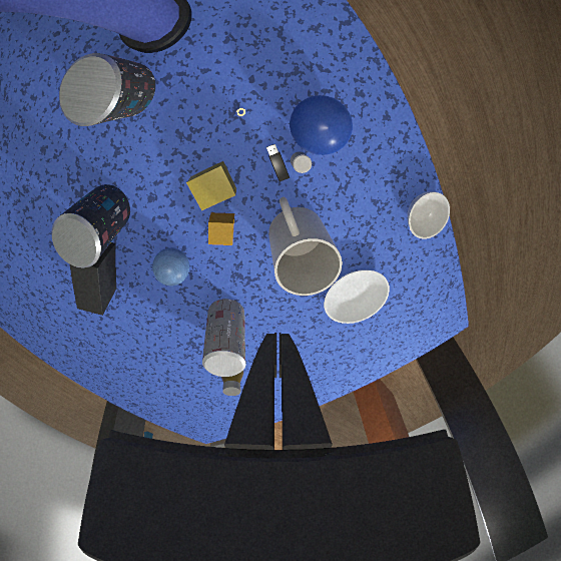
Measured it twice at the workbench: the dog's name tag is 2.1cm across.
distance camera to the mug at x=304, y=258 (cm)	41.3
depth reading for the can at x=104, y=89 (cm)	16.3
